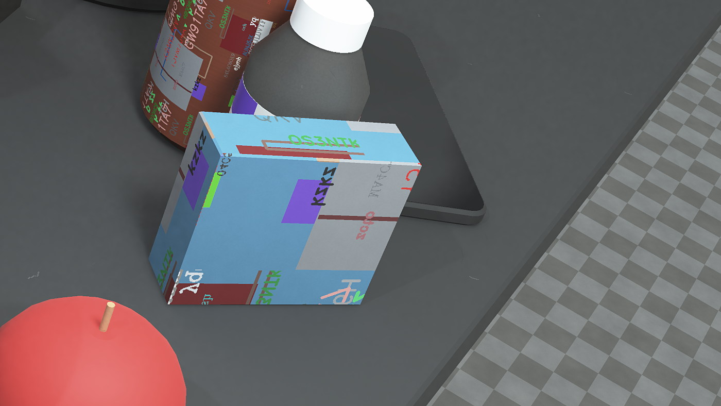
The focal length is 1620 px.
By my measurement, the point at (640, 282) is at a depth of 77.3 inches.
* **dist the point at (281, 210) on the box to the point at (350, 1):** 2.9 inches
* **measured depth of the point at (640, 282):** 77.3 inches
